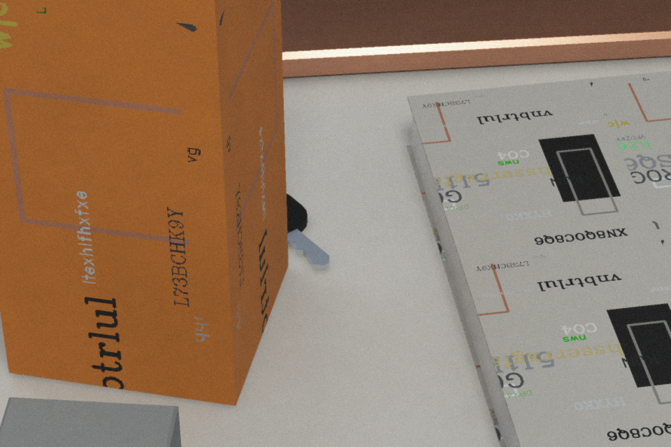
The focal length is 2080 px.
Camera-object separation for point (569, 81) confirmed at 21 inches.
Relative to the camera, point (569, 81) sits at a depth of 21 inches.
